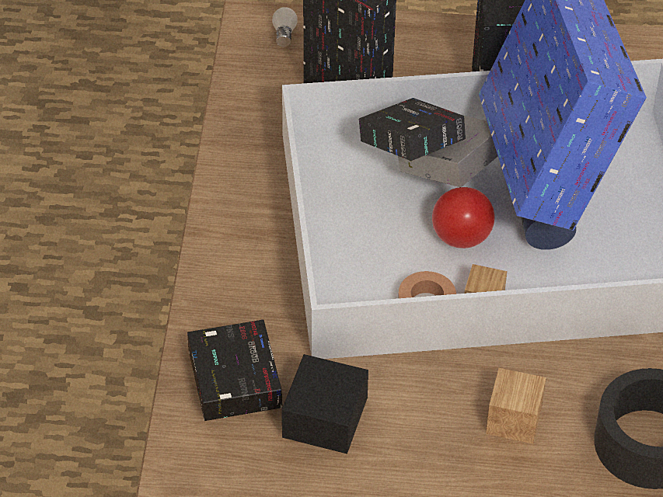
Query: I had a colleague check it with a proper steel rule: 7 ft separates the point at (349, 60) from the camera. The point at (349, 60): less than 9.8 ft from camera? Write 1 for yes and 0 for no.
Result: 1
